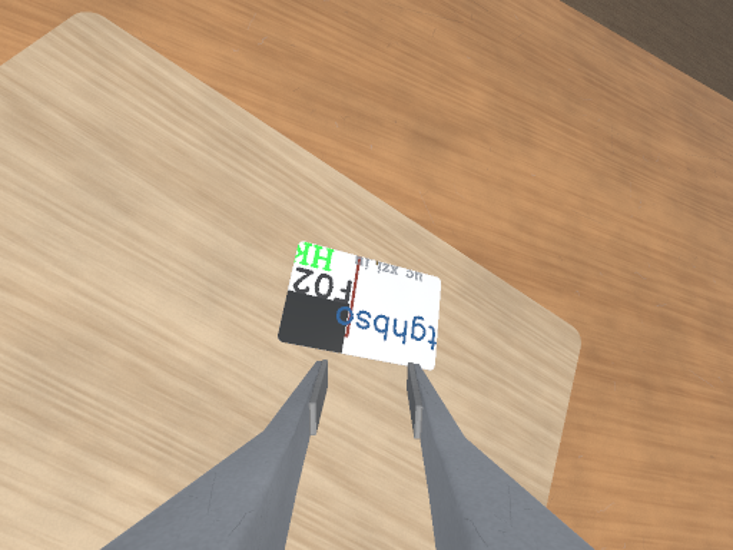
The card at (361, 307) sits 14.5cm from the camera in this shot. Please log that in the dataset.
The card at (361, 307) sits 14.5cm from the camera.
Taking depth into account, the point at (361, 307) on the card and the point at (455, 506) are 10.1cm apart.
